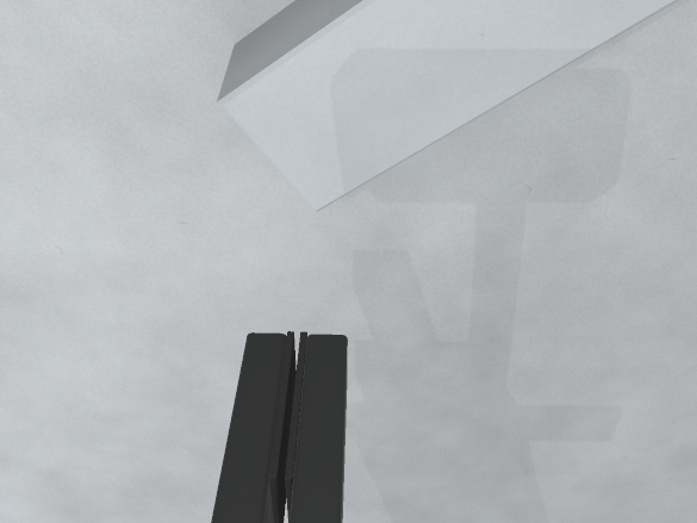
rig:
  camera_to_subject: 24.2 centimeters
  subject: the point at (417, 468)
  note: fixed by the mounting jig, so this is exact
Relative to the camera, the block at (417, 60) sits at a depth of 11.9 centimeters.
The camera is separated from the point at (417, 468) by 24.2 centimeters.
